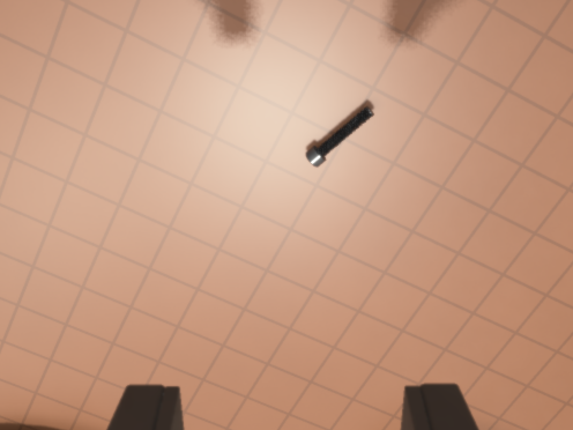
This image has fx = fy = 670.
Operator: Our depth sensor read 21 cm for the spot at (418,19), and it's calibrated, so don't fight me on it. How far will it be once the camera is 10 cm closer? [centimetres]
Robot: 11 cm
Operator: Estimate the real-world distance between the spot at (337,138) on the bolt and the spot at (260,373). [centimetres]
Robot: 10.8 cm
